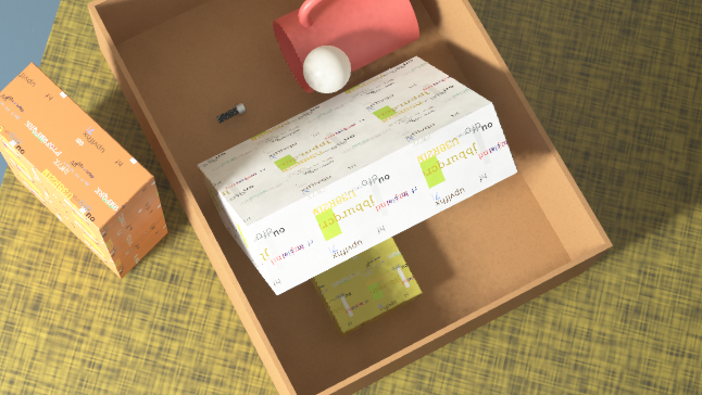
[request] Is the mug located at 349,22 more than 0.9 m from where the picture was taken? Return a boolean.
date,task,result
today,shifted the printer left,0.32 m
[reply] True
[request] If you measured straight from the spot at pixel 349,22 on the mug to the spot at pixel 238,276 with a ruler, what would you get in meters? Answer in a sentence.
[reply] Measured point to point, the spot at pixel 349,22 on the mug and the spot at pixel 238,276 are 0.25 m apart.
